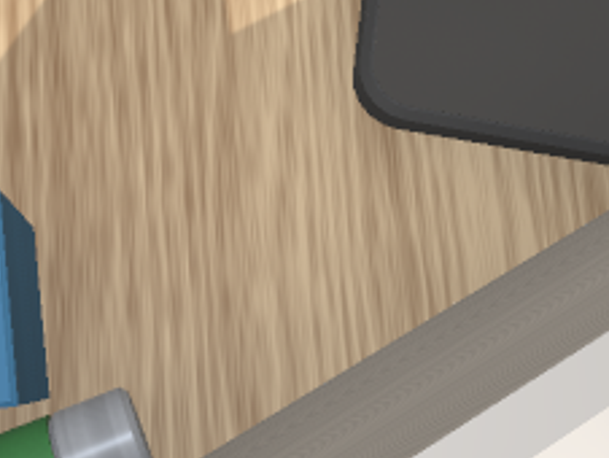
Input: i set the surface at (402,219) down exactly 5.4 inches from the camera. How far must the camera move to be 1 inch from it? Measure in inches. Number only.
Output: 4.4
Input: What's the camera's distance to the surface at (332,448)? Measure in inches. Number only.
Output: 3
